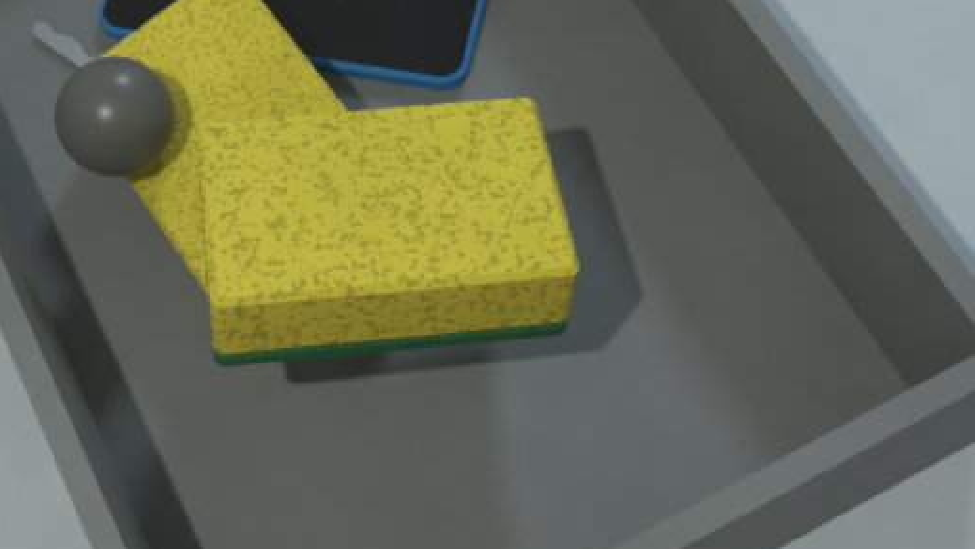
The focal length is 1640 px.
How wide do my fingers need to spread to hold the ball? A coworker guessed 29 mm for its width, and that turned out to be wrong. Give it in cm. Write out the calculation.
Depth ~ 53.3 cm
Edge pixels: (56, 116), (174, 116)
Size in pixels = 174 - 56 = 118 px
Physical size = depth * size in pixels / focal length = 53.3 * 118 / 1640 = 3.8 cm
